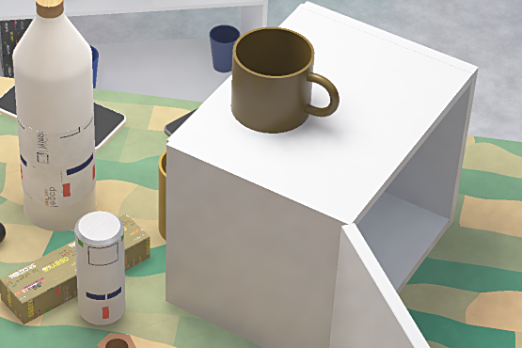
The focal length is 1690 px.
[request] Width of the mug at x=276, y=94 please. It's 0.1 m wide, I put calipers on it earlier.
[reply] The true width of the mug at x=276, y=94 is 0.1 m.
